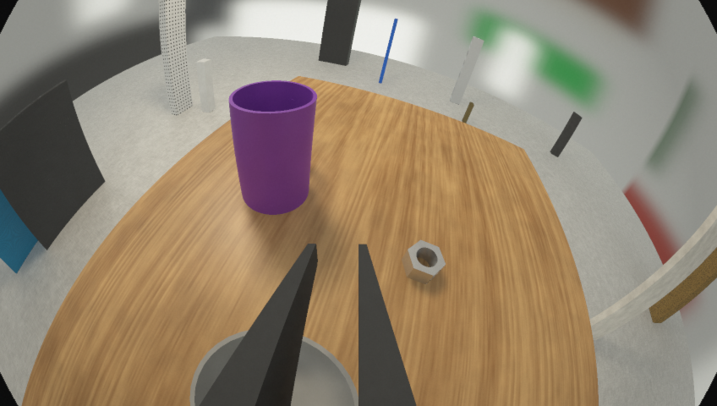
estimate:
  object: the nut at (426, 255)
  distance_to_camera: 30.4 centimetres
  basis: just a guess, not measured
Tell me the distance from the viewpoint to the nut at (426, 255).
Looks like 21.7 centimetres.
